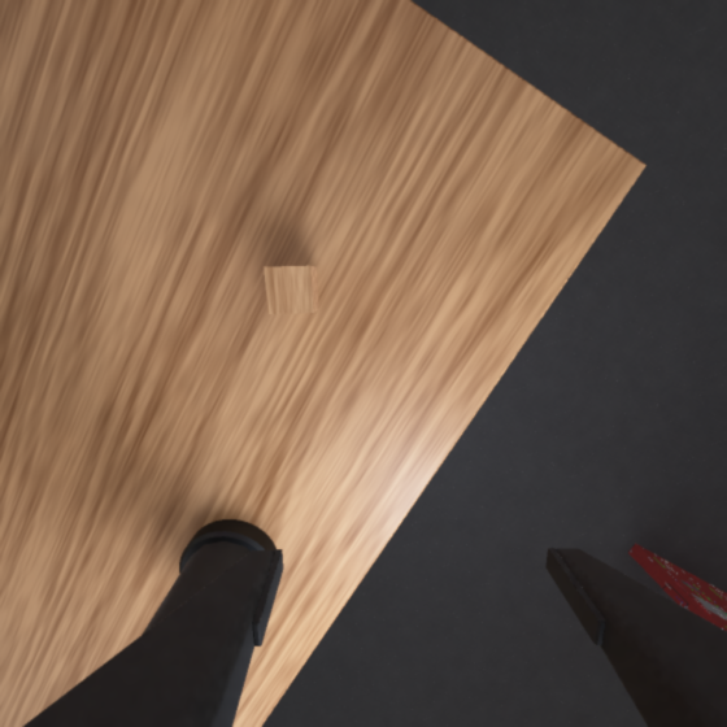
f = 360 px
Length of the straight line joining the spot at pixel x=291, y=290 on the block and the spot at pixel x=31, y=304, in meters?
~0.225m
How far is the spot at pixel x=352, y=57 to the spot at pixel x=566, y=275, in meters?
It's about 0.229m.
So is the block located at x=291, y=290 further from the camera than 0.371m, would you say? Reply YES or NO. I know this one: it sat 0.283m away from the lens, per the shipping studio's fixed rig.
NO
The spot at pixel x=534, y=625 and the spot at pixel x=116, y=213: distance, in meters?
It comes to 1.874m.
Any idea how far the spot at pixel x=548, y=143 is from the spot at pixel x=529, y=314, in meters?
Straight line: 0.139m.
